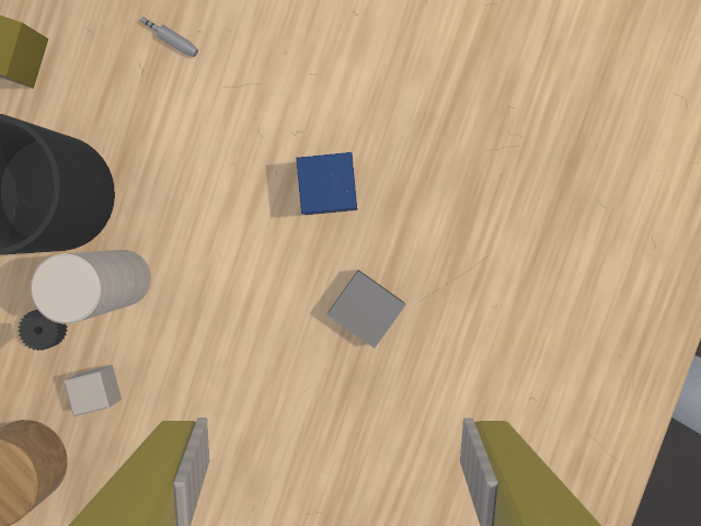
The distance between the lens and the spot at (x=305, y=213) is 38.6 cm.
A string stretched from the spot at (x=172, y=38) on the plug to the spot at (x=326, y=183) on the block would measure 13.5 cm.
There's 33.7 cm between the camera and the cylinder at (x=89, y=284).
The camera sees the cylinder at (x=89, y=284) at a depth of 33.7 cm.
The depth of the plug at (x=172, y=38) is 40.6 cm.
